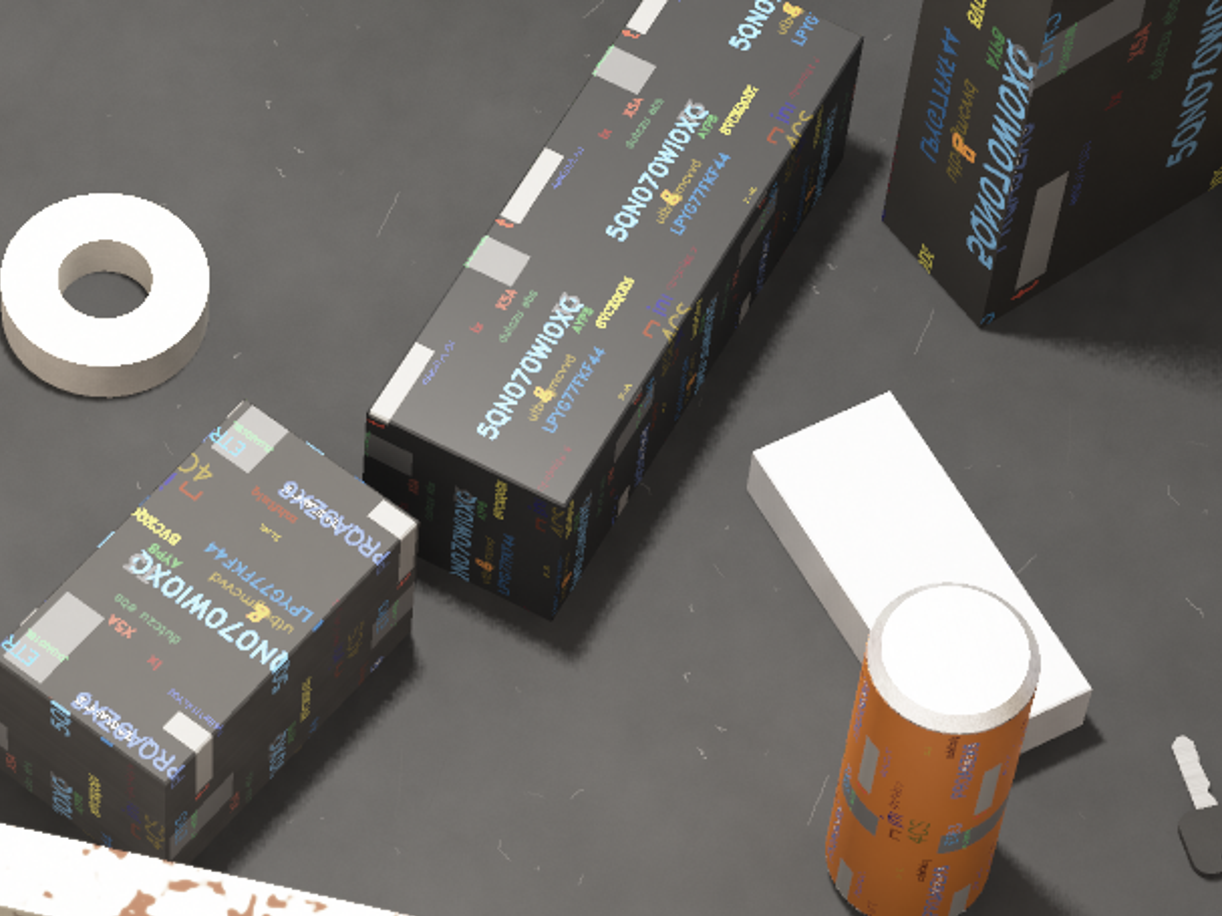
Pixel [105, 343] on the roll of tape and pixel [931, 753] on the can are 0.34 metres apart.
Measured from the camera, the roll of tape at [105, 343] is 1.93 metres away.
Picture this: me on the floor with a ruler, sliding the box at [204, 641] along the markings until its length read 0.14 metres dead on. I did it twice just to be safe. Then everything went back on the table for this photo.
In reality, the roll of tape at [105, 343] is 0.07 metres wide.
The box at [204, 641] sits 1.78 metres from the camera.
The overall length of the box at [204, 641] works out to 0.14 metres.
